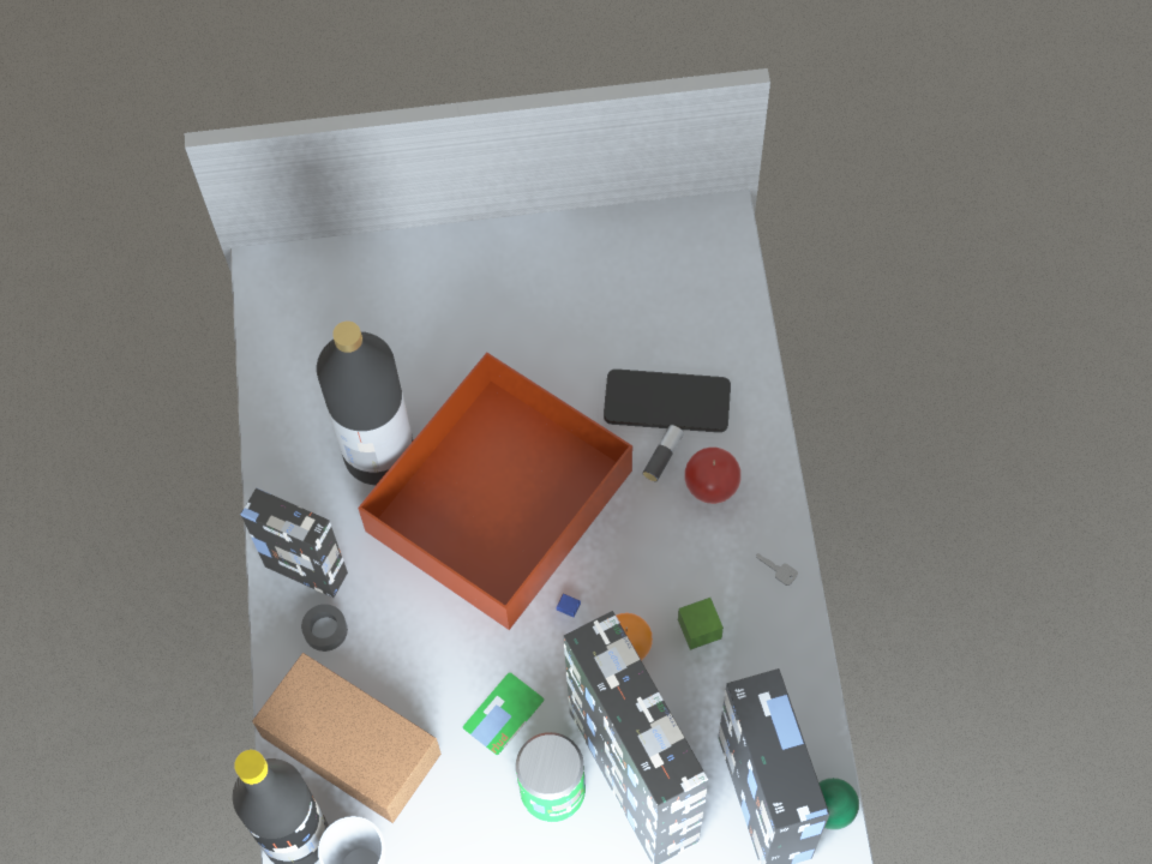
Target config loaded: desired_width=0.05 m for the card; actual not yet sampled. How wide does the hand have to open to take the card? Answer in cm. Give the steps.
Distance ≈ 224.6 cm
Edge pixels: (486, 699), (520, 727)
Size in pixels = sqrt((520 - 486)^2 + (727 - 699)^2) = 44 px
Focal length ≈ 1960 px
Actual size = distance * size in pixels / focal length = 224.6 * 44 / 1960 = 5.0 cm
